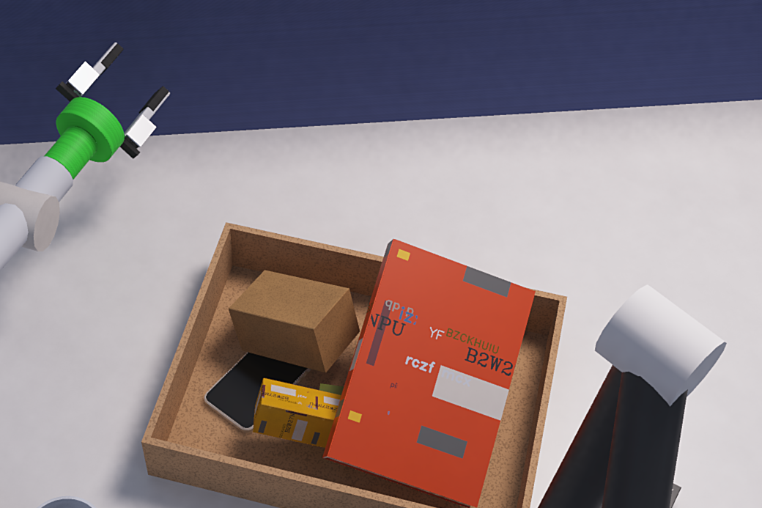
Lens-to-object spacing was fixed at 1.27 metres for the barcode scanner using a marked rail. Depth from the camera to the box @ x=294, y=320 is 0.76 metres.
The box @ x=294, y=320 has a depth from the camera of 0.76 metres.
